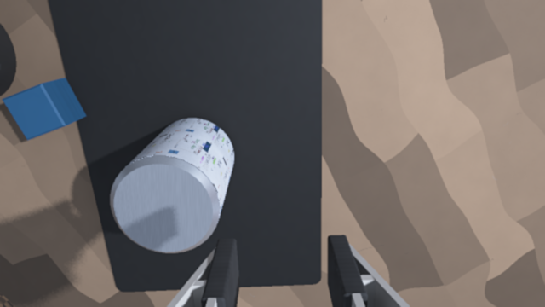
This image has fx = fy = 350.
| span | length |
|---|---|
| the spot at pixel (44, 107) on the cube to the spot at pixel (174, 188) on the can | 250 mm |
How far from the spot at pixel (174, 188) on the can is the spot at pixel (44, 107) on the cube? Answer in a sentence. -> The vector from the spot at pixel (44, 107) on the cube to the spot at pixel (174, 188) on the can has a length of 250 mm.
